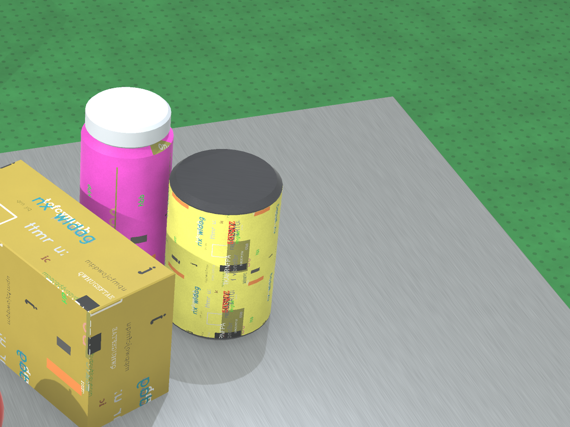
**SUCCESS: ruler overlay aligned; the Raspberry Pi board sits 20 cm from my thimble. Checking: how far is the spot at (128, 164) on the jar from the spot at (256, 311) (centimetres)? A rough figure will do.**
About 13 cm.

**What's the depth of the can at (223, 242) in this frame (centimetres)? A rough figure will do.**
119 cm from the camera.

